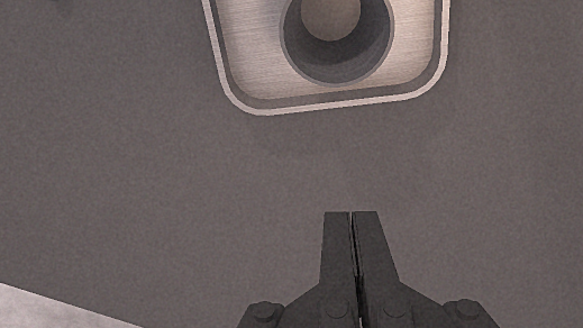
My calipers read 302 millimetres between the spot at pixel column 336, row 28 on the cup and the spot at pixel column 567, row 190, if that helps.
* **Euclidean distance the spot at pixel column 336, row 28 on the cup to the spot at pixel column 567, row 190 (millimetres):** 302
